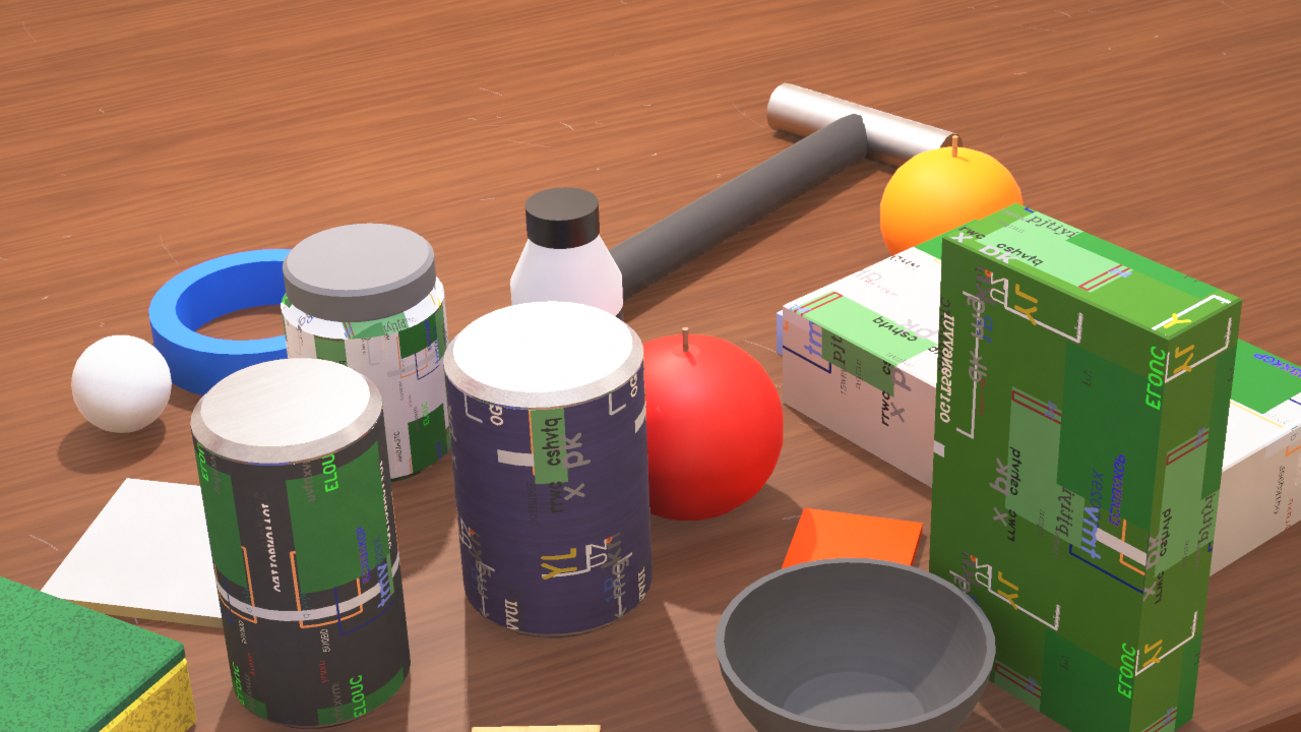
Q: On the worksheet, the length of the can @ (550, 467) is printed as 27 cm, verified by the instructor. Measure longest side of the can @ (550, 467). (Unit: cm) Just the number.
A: 27
